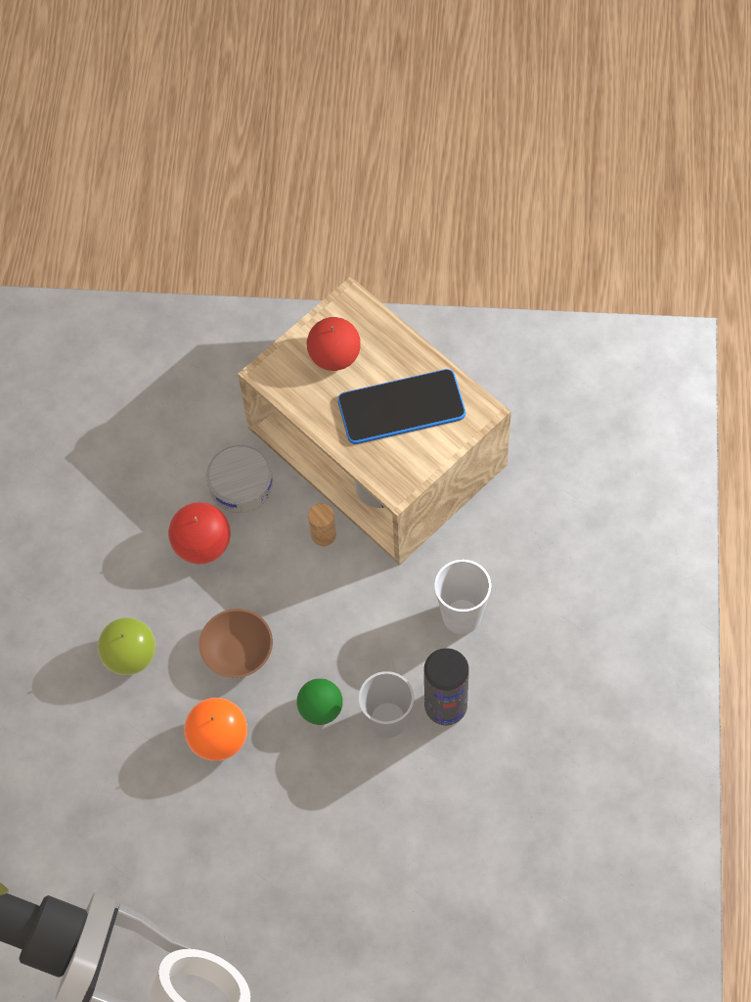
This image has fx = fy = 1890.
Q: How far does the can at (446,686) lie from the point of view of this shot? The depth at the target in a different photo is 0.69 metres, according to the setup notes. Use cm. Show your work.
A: True size ~ 5.1 cm
Endpoints: (424, 686), (467, 686)
Size in pixels = 467 - 424 = 43 px
Distance from the camera = focal length * true size / size in pixels = 1890 * 5.1 / 43 = 224.2 cm
